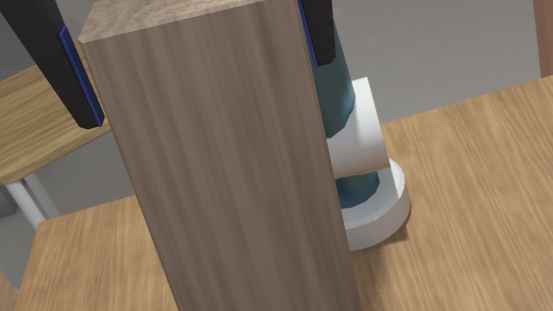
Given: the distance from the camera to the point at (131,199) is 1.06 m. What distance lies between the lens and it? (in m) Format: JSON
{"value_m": 1.06}
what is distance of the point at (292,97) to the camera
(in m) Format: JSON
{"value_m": 0.25}
